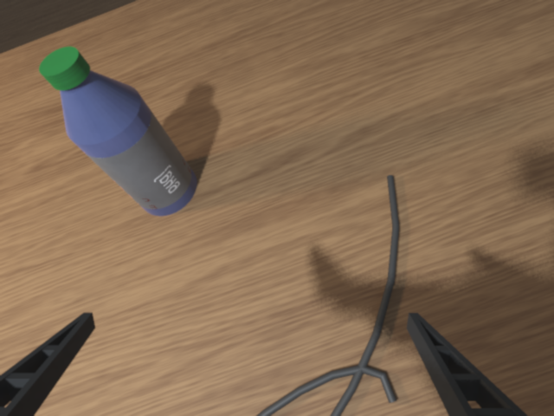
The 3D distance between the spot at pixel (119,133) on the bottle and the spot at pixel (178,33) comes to 327 millimetres.
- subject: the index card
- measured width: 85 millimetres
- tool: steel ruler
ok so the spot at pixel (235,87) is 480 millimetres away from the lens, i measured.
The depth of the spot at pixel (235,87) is 480 millimetres.
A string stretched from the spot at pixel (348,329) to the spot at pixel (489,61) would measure 338 millimetres.
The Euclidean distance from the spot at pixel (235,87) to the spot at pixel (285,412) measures 375 millimetres.
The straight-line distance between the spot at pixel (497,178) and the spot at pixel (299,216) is 189 millimetres.
